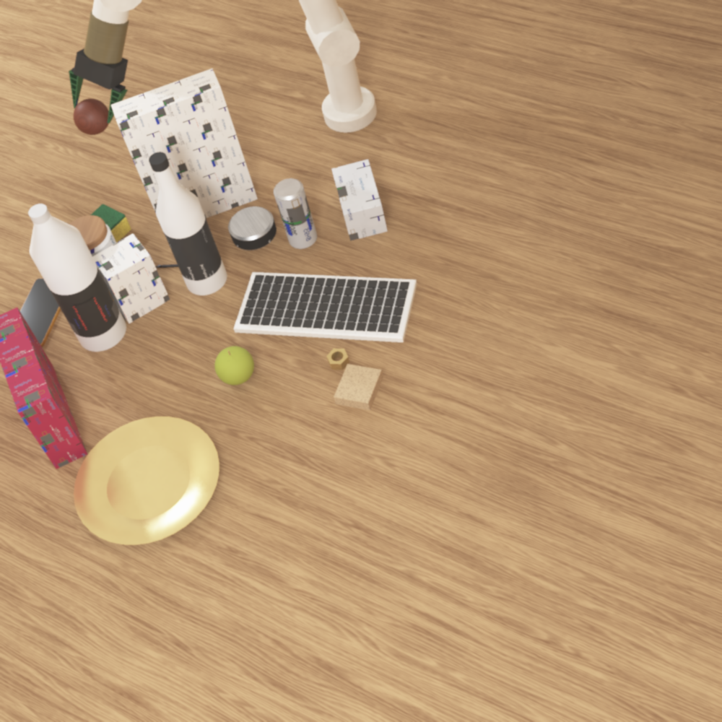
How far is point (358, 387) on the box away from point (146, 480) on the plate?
0.37 m

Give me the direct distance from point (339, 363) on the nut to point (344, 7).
0.98 m

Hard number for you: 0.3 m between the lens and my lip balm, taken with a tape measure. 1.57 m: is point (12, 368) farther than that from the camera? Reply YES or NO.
YES

